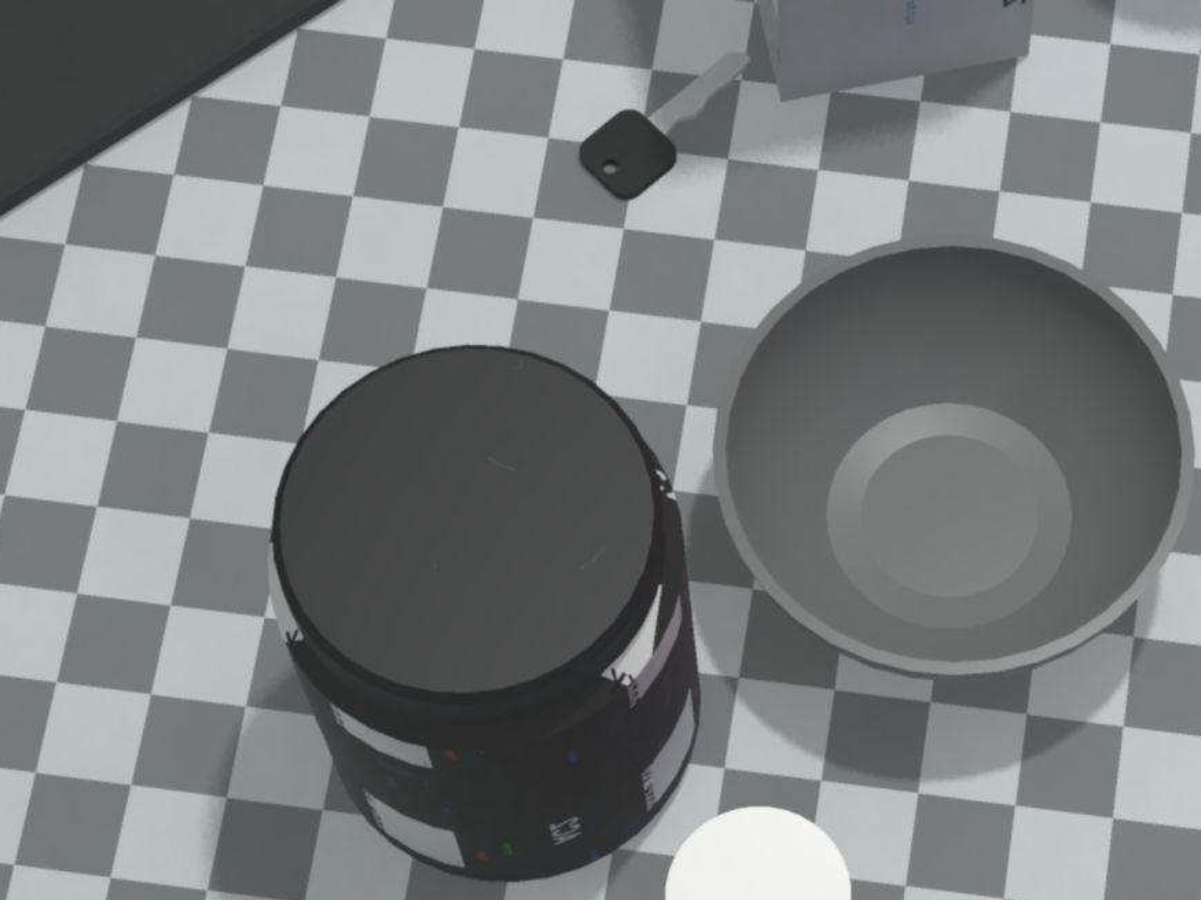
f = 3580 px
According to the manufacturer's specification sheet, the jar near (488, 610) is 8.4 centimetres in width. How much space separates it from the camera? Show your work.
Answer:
Actual span ≈ 8.4 cm (as stated)
Endpoints: (283, 637), (688, 590)
Apparent span = √((688 - 283)² + (637 - 590)²) = 408 px
Distance = focal length × actual span / apparent span = 3580 × 8.4 / 408 = 73.7 cm
